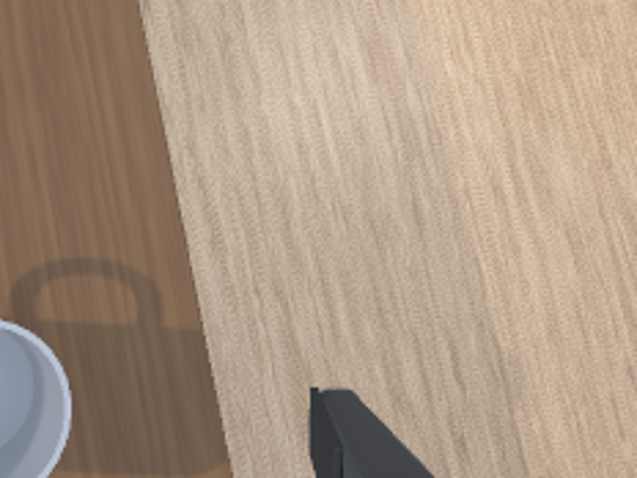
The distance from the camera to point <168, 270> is 450 mm.
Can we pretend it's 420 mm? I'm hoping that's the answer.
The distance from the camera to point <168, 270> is 450 mm.
